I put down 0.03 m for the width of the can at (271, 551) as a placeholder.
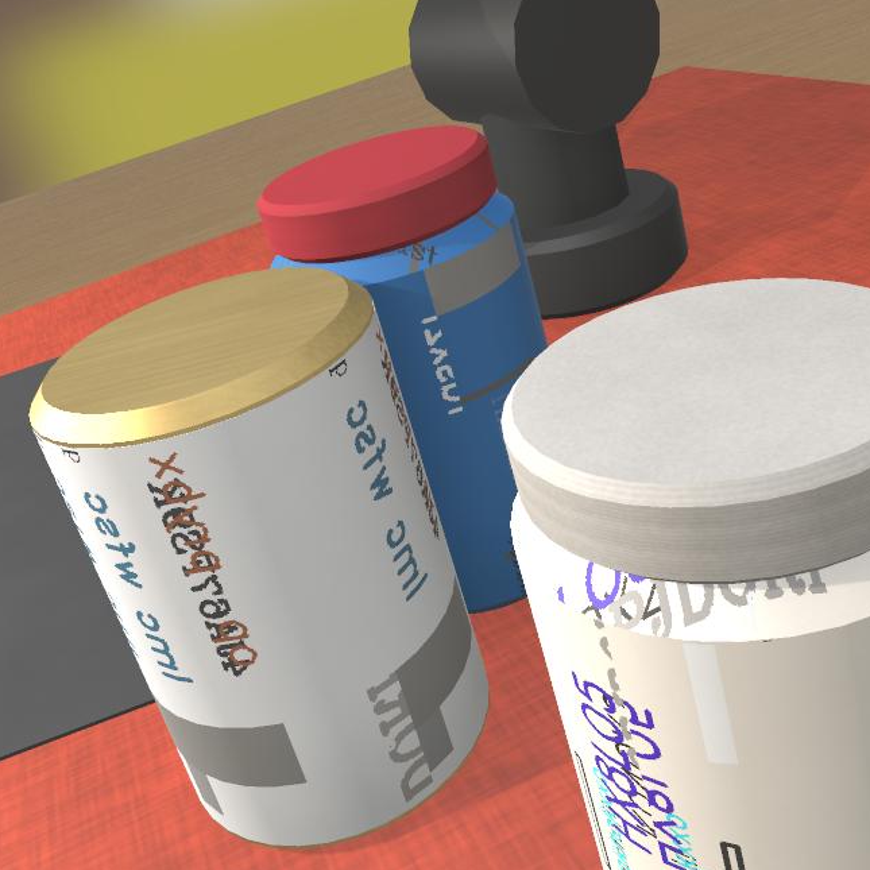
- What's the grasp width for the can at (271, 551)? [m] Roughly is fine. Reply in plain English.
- 0.07 m, roughly.
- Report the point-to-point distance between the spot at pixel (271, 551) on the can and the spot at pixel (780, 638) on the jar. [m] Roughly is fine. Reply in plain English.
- Just about 0.1 m.
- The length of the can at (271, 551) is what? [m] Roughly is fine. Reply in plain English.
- It's about 0.12 m long.
